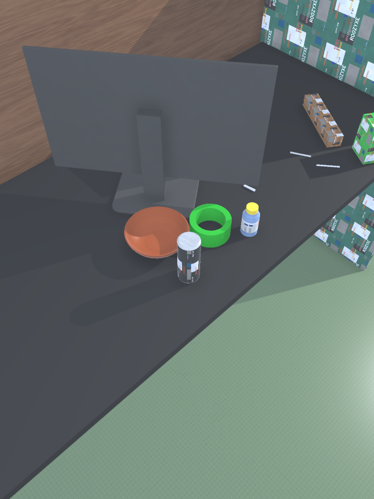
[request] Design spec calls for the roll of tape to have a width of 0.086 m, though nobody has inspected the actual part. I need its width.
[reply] 0.102 m, roughly.
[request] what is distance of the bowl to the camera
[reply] The camera is 1.23 m from the bowl.
